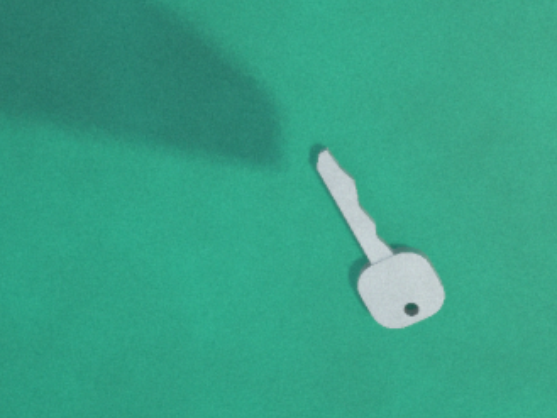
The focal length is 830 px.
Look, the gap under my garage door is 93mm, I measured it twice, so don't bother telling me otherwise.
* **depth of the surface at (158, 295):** 222mm
